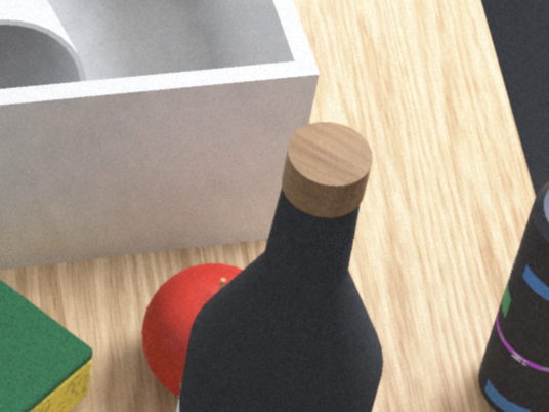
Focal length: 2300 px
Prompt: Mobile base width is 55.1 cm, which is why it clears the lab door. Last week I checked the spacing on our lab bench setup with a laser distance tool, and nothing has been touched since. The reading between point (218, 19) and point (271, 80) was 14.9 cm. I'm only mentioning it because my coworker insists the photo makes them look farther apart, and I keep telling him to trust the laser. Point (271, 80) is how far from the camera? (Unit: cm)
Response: 107.4 cm

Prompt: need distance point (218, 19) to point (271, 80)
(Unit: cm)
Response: 14.9 cm

